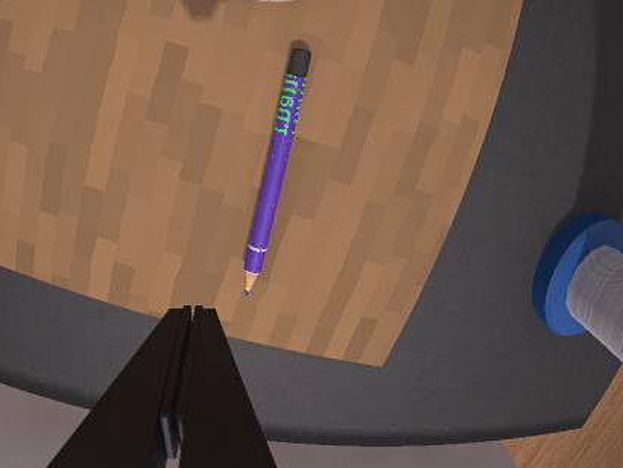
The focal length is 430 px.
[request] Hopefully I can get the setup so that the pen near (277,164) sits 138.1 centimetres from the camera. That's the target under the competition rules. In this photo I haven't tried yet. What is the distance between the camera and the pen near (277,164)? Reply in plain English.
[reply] Relative to the camera, the pen near (277,164) sits at a depth of 20.5 centimetres.
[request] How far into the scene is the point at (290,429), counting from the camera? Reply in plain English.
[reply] The distance from the camera to the point at (290,429) is 28.8 centimetres.
